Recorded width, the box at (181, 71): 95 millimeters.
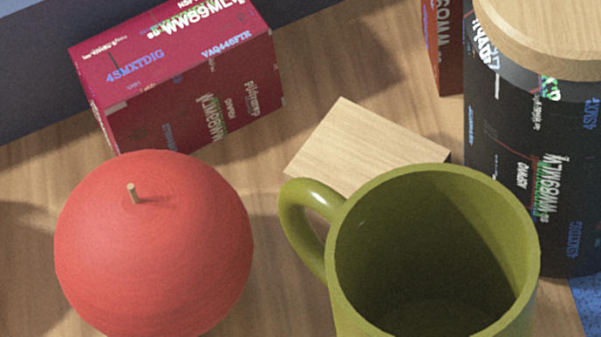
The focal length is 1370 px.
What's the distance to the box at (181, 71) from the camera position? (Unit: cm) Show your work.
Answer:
Physical size ~ 9.5 cm (your figure)
Edges: (95, 117), (271, 32)
Size in pixels = sqrt((271 - 95)**2 + (117 - 32)**2) = 195 px
Depth = focal length * physical size / size in pixels = 1370 * 9.5 / 195 = 66.7 cm
